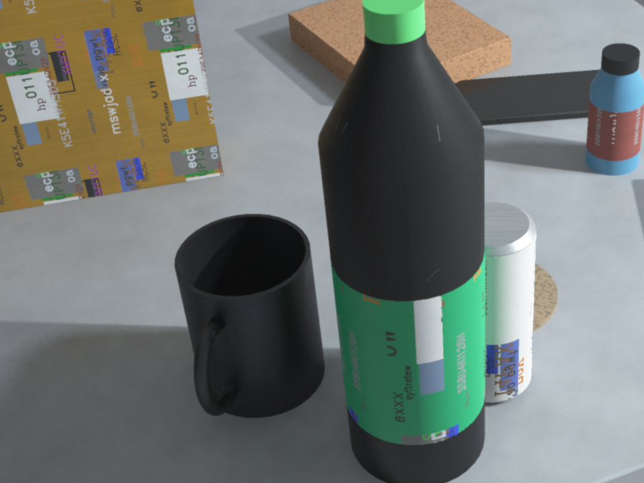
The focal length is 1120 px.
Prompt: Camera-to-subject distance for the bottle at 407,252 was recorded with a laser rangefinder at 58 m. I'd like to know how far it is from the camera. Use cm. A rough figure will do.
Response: About 58 cm, going by the photo. Is 58 m a typo?

